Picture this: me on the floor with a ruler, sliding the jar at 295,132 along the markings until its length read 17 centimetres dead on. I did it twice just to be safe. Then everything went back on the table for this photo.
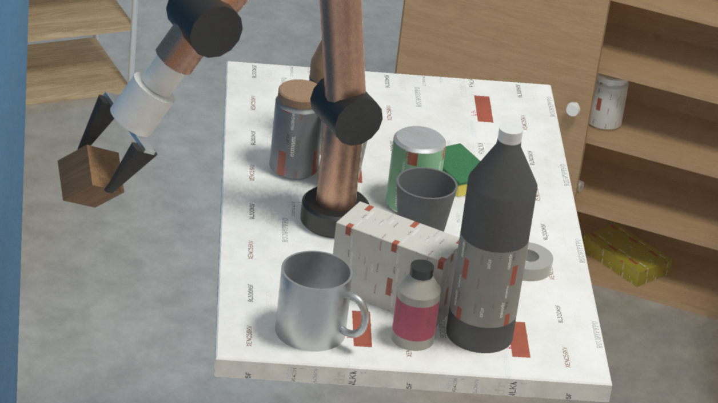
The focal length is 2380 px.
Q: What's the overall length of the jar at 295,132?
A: 17 centimetres.
